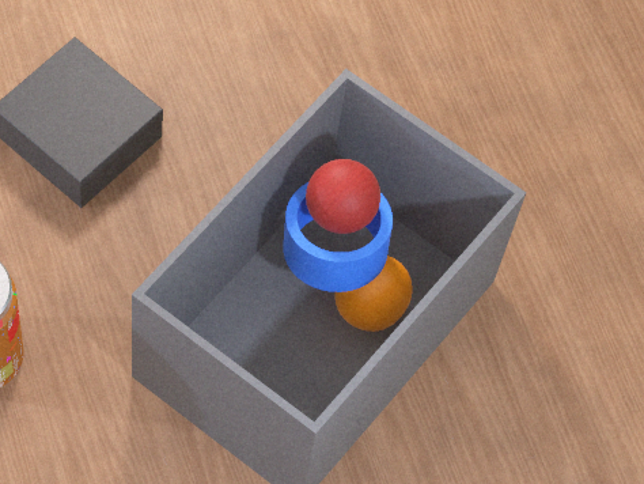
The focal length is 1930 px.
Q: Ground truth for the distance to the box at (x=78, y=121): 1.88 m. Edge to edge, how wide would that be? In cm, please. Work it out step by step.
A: Depth = 188.0 cm (given)
Opposite edges: (27, 78), (129, 165)
Apparent size = sqrt((129 - 27)**2 + (165 - 78)**2) = 134 px
True size = depth * apparent size / focal length = 188.0 * 134 / 1930 = 13.1 cm
